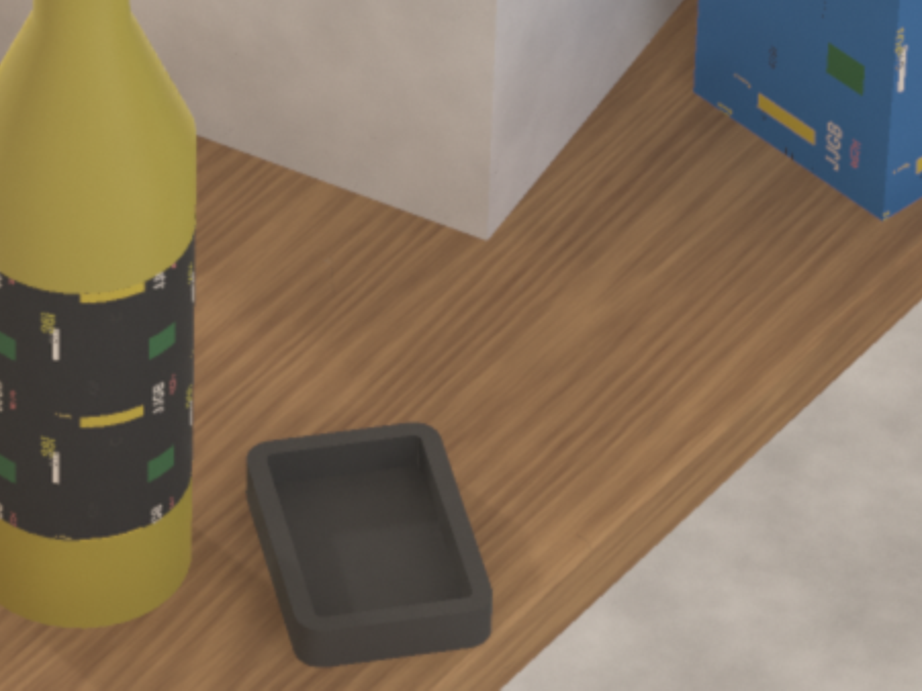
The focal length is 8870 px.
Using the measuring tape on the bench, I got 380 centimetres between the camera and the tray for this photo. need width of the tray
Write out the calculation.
Depth = 380.0 cm (from the question)
Endpoints: (266, 558), (471, 530)
Span in pixels = √((471 - 266)² + (558 - 530)²) = 207 px
Real span = depth · span in pixels / focal length = 380.0 · 207 / 8870 = 8.9 cm
